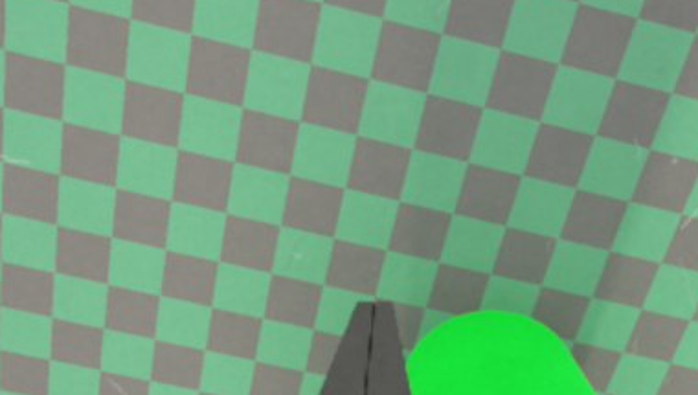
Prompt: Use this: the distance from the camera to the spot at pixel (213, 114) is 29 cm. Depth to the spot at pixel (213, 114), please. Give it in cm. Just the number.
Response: 29

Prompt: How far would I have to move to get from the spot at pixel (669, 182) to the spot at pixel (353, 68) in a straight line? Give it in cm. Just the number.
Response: 14

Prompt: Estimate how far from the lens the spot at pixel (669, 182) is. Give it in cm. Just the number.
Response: 28

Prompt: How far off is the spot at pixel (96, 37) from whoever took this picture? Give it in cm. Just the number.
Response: 28

